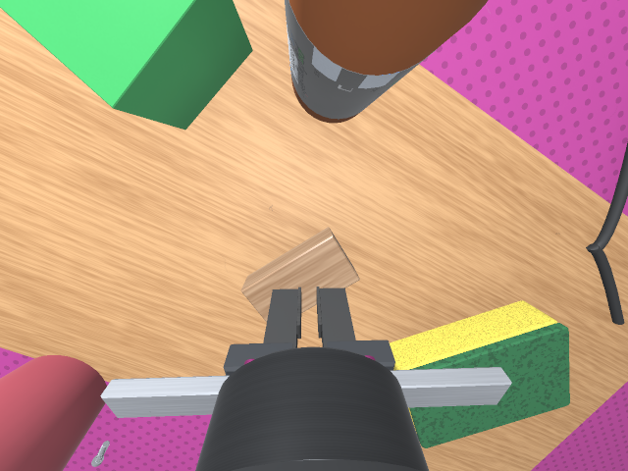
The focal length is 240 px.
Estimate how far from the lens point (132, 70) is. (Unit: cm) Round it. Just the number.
8
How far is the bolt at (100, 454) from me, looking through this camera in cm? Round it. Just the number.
20
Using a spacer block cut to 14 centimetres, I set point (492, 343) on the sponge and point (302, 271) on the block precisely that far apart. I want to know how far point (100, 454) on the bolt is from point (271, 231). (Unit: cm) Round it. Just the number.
25
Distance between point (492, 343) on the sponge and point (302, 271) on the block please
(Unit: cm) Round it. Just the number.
14
